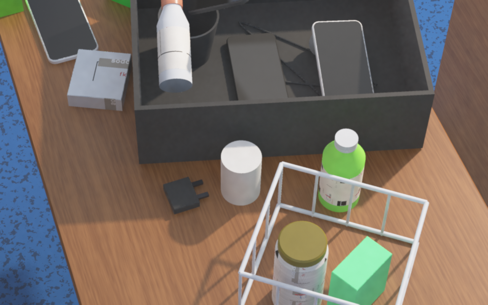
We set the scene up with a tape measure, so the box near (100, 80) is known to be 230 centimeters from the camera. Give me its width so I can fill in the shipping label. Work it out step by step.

Distance = 230.0 cm (from the question)
Endpoints: (71, 77), (128, 82)
Apparent size = √((128 - 71)² + (82 - 77)²) = 57 px
Focal length ≈ 1220 px
Actual size = distance · apparent size / focal length = 230.0 · 57 / 1220 = 10.7 cm
